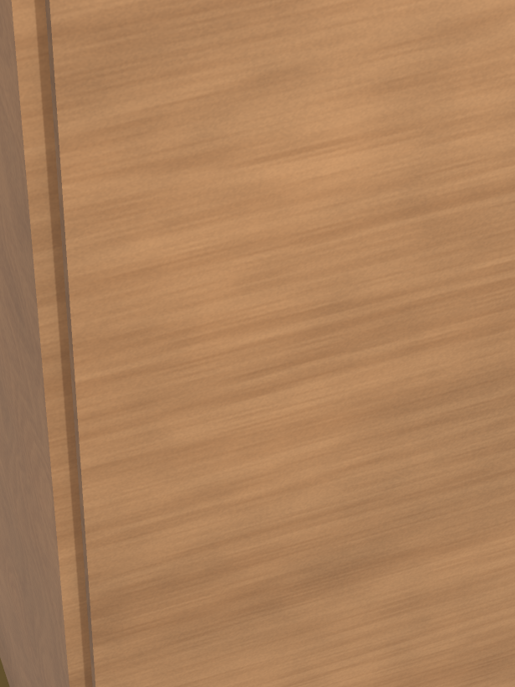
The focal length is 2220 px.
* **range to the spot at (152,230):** 46.3 cm.
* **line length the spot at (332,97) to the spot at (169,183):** 3.8 cm.
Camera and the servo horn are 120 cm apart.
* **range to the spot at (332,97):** 45.2 cm.
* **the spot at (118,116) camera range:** 43.5 cm.
